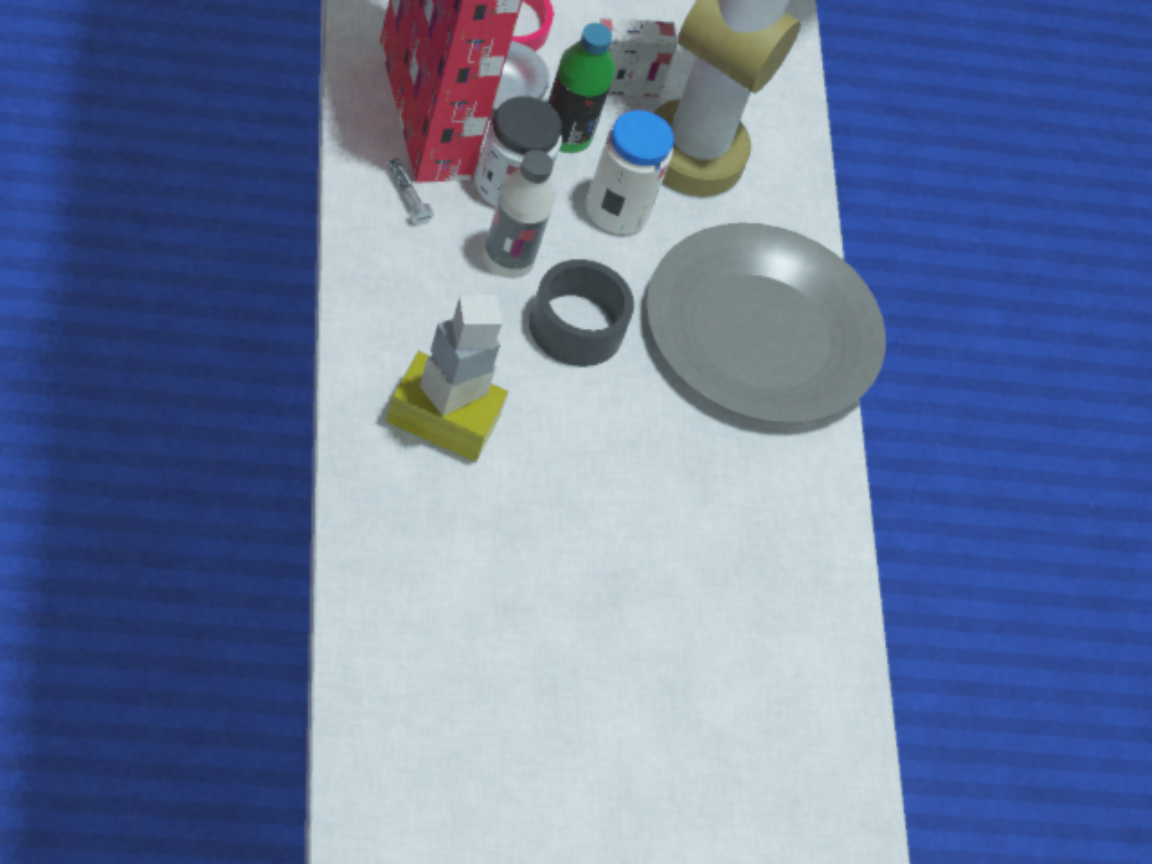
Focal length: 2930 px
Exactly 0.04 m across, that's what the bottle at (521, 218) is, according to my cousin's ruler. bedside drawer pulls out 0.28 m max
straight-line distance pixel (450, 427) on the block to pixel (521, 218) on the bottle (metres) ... 0.19
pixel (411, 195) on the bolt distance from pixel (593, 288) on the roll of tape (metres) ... 0.17
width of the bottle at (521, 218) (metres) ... 0.04
